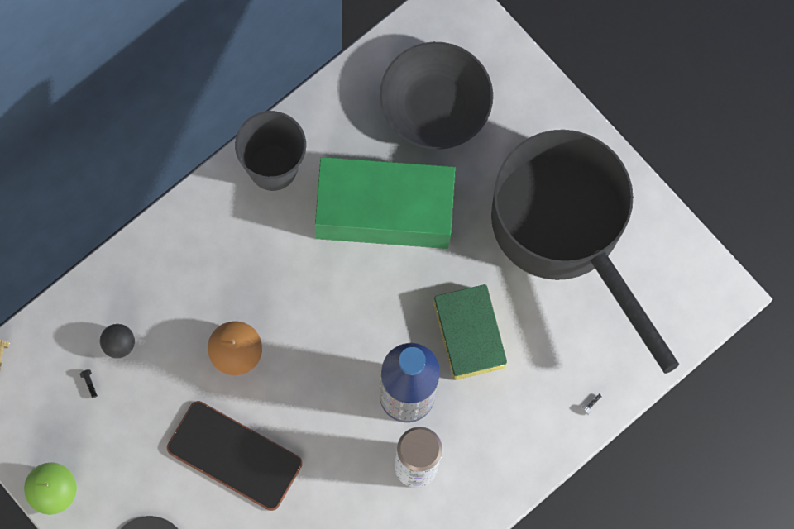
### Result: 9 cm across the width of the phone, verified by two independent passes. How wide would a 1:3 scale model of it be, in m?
0.03 meters.

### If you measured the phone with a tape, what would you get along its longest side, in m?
0.19 meters.

